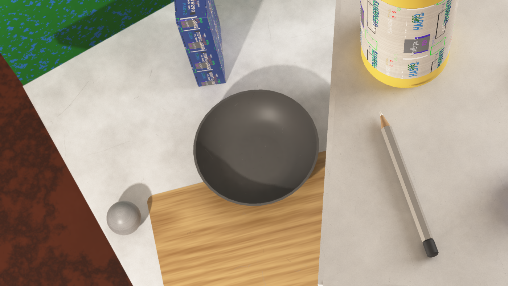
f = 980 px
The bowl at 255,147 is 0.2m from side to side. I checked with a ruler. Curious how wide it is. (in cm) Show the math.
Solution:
Real span: about 20.0 cm, as given
Answer: 20.0 cm
